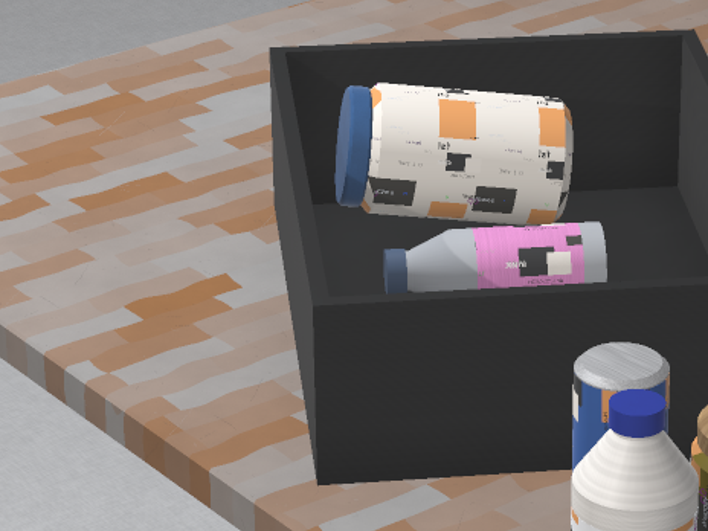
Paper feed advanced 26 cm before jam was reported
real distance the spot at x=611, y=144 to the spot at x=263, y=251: 26 cm.
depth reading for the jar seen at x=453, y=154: 201 cm.
